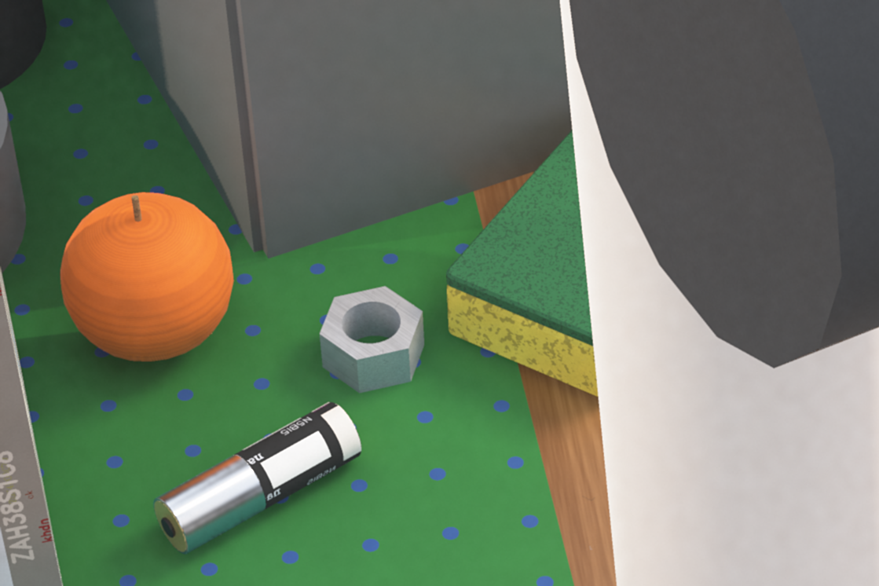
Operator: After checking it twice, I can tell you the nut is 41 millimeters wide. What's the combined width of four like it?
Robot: 164 millimeters
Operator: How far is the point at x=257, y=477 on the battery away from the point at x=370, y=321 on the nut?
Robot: ~103 millimeters
